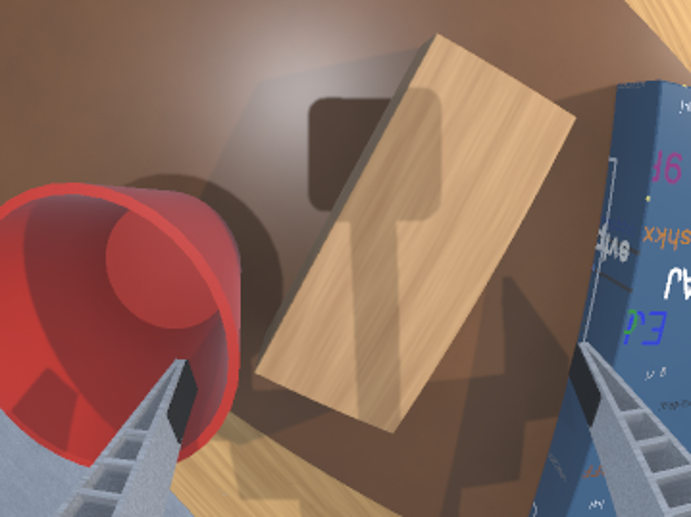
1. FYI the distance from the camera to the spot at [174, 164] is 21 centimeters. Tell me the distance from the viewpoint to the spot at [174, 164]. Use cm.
21
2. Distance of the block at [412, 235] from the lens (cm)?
18.1
